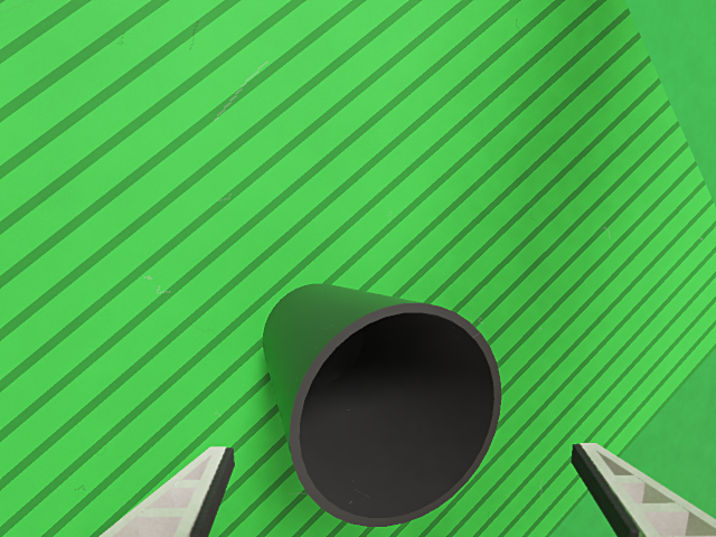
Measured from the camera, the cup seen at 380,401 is 22.8 cm away.
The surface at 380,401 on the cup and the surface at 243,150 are 12.3 cm apart.
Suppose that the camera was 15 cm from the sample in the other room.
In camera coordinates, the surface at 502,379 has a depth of 29.8 cm.
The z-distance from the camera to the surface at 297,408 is 15.3 cm.
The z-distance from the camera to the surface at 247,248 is 23.4 cm.
